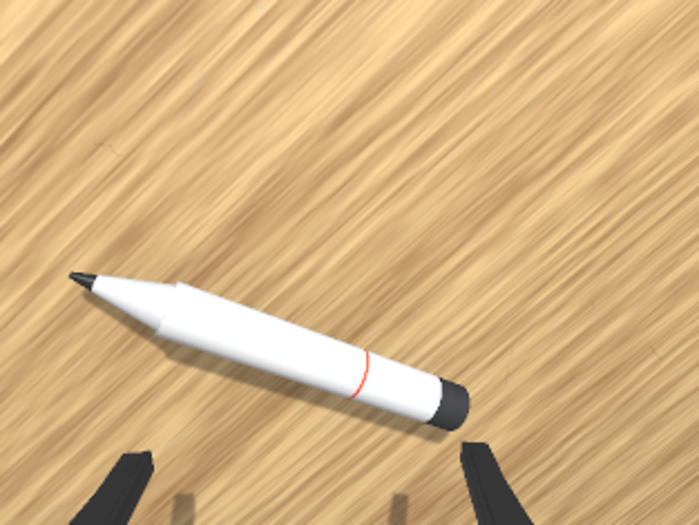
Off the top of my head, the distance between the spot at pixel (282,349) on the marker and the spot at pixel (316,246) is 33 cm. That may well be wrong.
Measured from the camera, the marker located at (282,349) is 14.1 cm away.
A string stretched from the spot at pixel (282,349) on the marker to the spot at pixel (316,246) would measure 2.9 cm.
